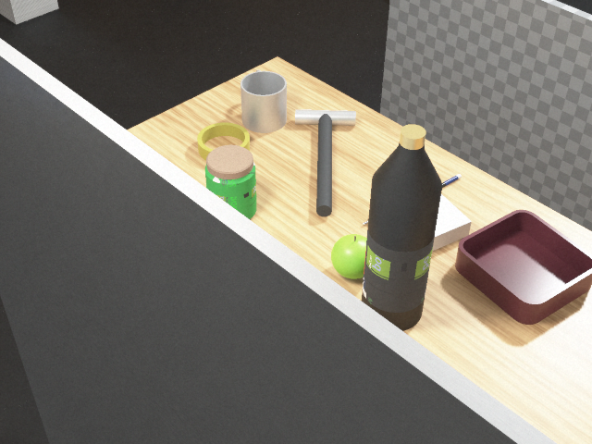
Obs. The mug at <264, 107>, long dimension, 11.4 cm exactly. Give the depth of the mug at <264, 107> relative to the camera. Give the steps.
True span = 11.4 cm (as stated)
Endpoints: (263, 71), (263, 132)
Span in pixels = 132 - 71 = 61 px
Focal length ≈ 840 px
Depth = focal length * true span / span in pixels = 840 * 11.4 / 61 = 157.0 cm
